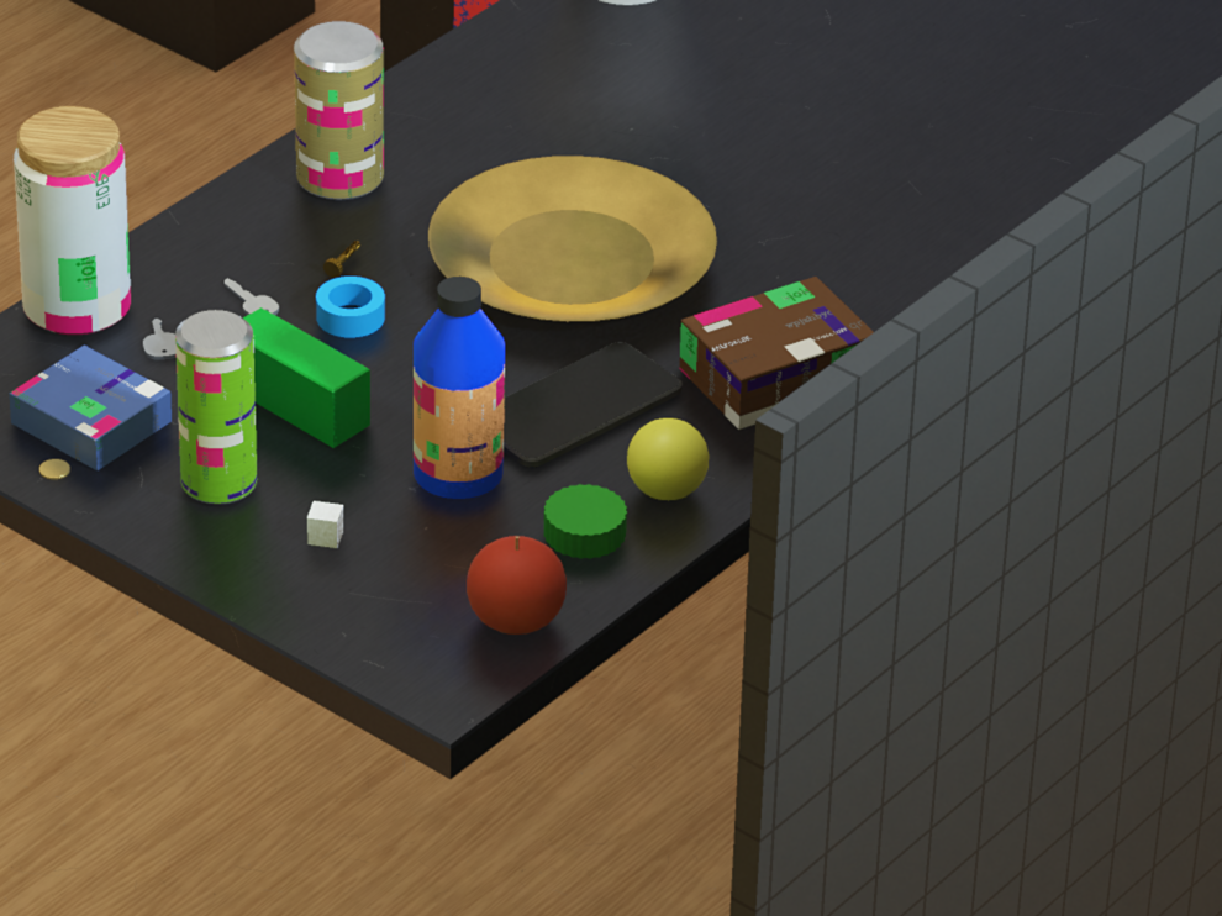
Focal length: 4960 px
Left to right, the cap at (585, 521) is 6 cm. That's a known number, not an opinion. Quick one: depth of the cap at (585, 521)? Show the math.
Real size = 6.0 cm (as stated)
Edge pixels: (544, 521), (626, 521)
Size in the image = 626 - 544 = 82 px
Depth = focal length * real size / size in the image = 4960 * 6.0 / 82 = 362.9 cm
